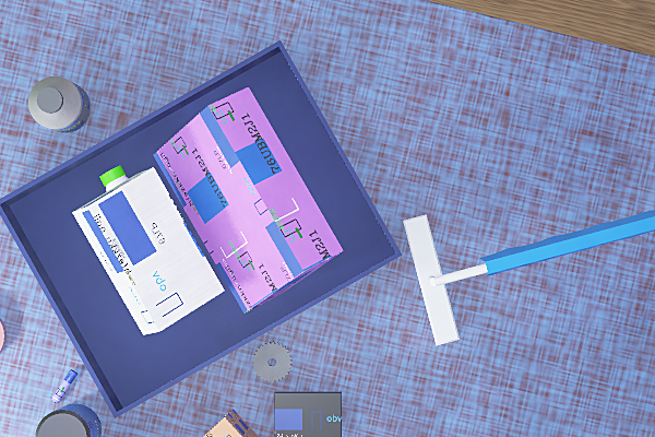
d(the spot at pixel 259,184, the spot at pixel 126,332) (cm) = 31
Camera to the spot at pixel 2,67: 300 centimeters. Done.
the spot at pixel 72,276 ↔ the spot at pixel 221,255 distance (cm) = 20
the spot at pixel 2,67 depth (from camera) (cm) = 300
